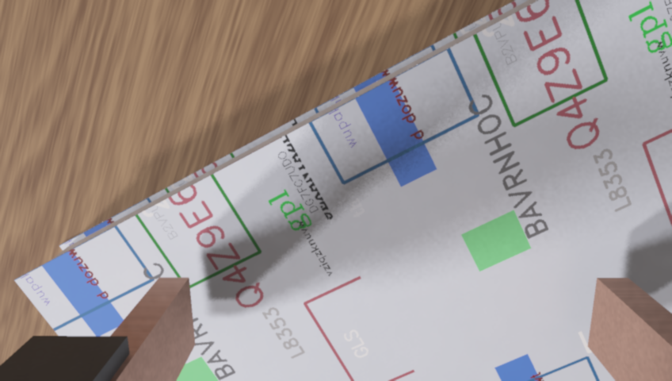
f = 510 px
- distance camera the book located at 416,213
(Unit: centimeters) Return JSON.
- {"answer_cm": 12.6}
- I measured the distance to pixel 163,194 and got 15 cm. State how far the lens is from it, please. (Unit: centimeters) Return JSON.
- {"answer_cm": 15}
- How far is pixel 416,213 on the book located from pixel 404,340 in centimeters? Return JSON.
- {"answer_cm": 3.7}
